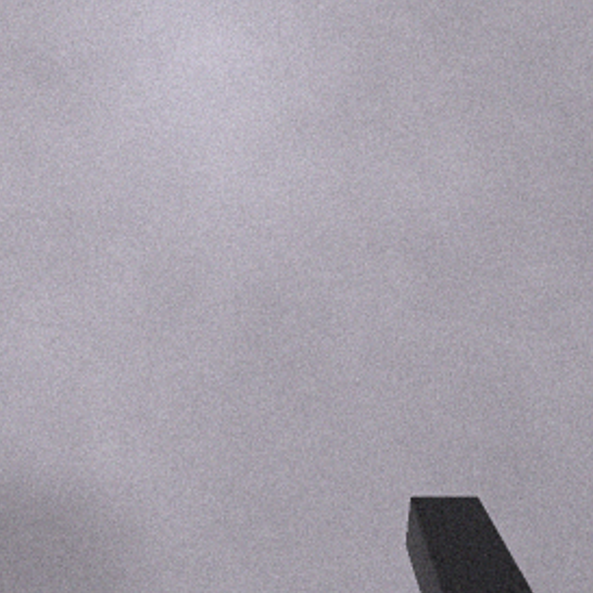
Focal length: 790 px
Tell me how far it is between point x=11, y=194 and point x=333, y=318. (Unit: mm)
It comes to 125 mm.
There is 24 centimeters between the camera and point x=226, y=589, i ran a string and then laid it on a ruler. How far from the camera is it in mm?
The answer is 240 mm.
